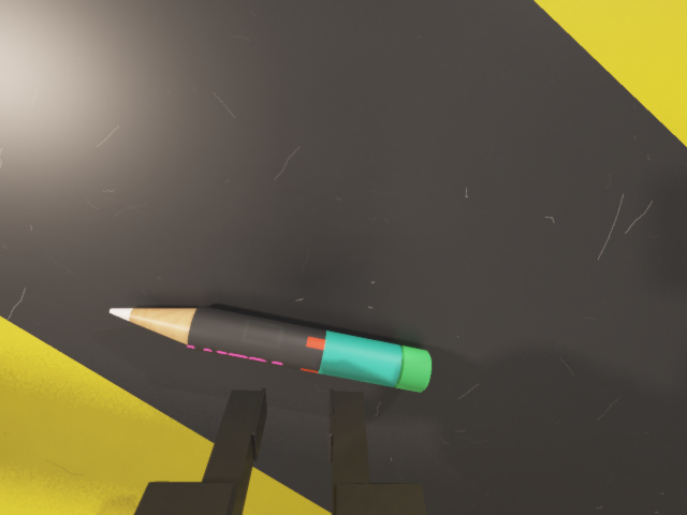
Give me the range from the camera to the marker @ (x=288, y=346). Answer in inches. About 5.9 inches.
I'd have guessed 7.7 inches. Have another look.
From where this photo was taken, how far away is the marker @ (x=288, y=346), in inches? About 5.9 inches.
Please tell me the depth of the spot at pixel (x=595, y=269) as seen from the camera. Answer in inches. About 6.5 inches.
